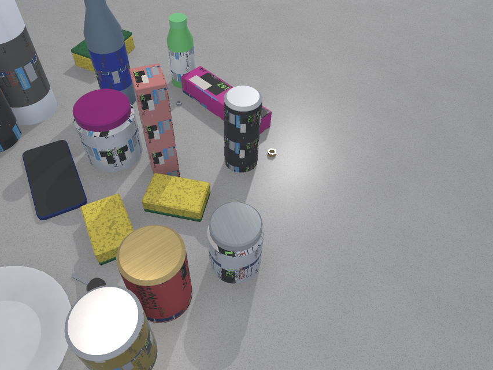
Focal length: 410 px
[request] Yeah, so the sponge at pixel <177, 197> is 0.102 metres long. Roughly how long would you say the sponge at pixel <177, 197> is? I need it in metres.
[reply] 0.102
